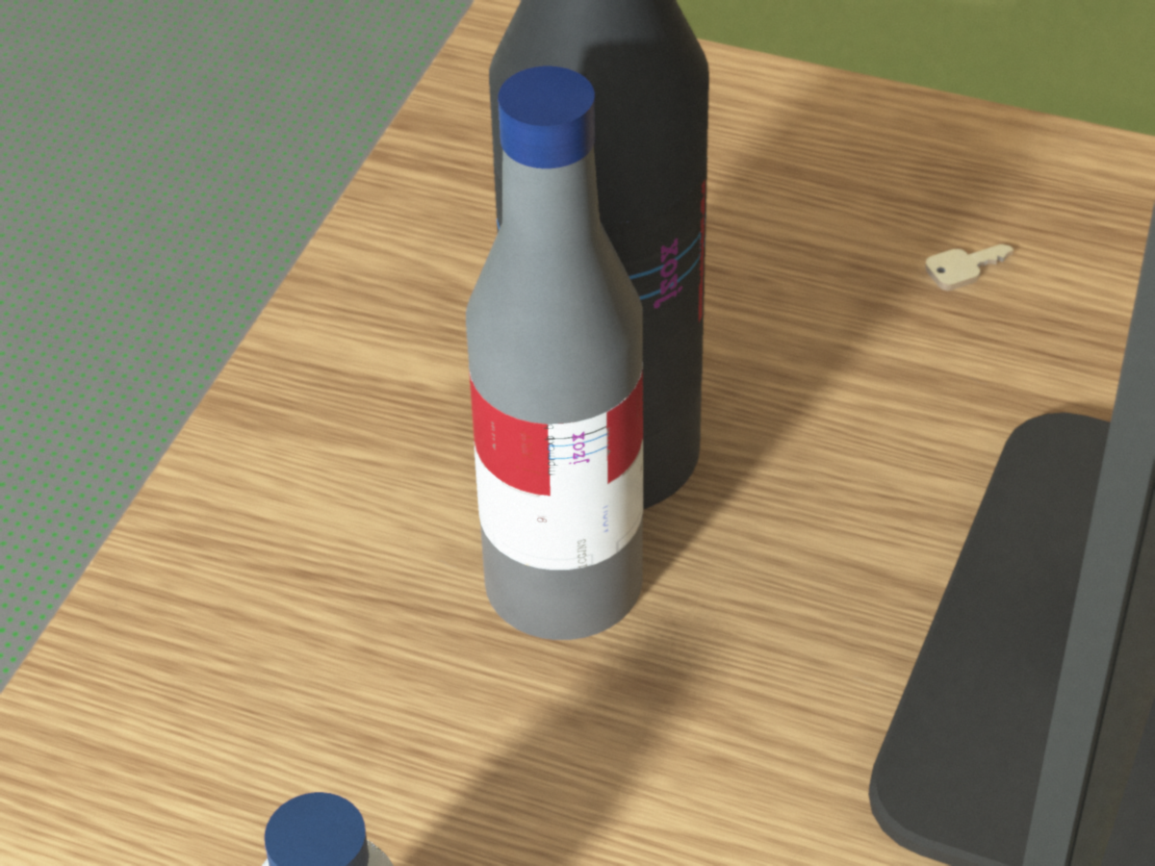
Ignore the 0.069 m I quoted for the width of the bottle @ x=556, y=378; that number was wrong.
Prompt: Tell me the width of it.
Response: 0.059 m

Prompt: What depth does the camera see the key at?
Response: 1.036 m

